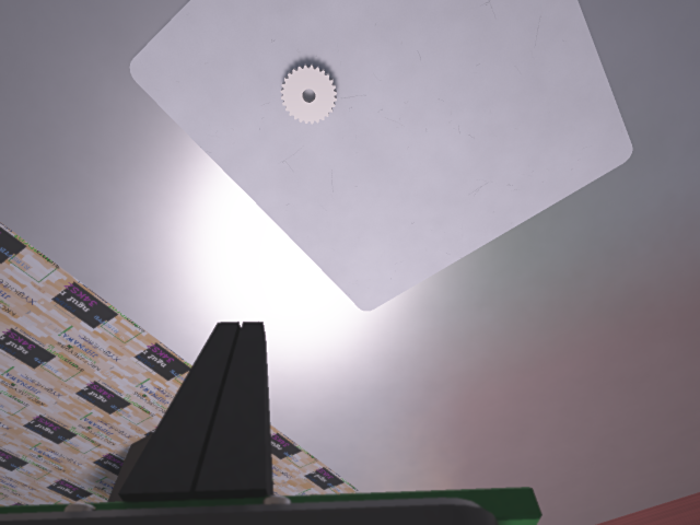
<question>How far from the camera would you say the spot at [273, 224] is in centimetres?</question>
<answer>41 cm</answer>
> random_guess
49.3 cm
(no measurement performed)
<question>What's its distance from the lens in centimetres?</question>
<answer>41 cm</answer>
